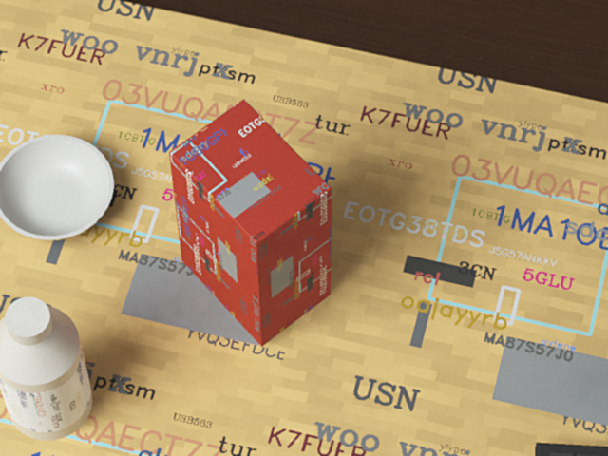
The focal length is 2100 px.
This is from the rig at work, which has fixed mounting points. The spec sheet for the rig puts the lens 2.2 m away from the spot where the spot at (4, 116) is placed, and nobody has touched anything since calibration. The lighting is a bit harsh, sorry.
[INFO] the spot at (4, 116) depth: 2.2 m
